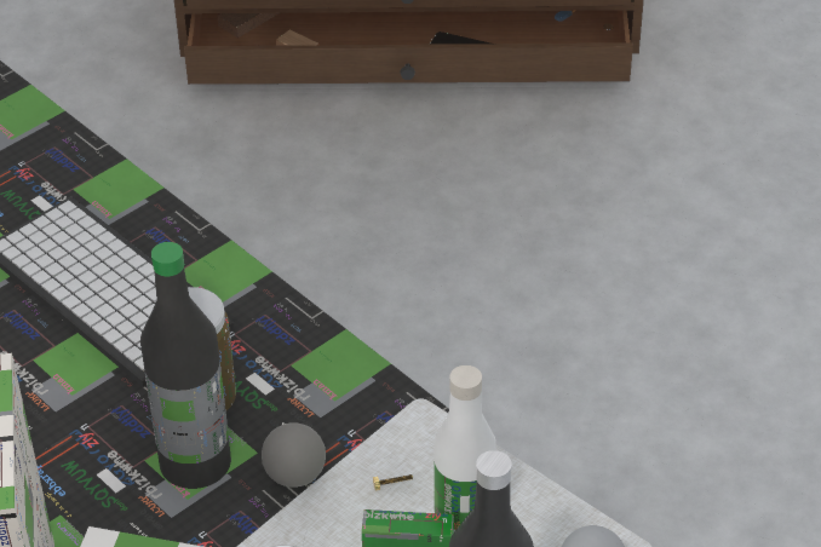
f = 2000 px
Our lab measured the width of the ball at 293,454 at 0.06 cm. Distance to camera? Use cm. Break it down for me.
0.06 cm can't be right, so I'll go by the picture.
Physical span ≈ 6.4 cm
Edge pixels: (262, 455), (325, 455)
Span in pixels = 325 − 262 = 63 px
Depth = focal length × physical span ÷ span in pixels = 2000 × 6.4 ÷ 63 = 203.2 cm
